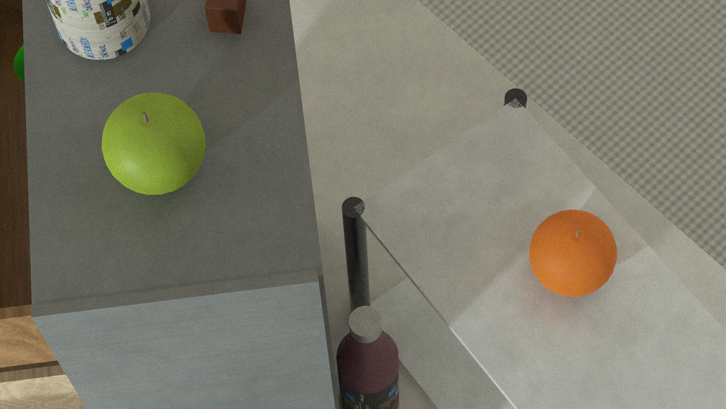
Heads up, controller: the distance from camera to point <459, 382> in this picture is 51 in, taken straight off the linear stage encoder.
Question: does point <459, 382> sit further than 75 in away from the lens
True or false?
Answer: false

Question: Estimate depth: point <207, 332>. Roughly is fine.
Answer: 34 in

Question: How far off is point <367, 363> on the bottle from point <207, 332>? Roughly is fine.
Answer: 13 in

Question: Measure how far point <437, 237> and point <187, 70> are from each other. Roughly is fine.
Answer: 12 in

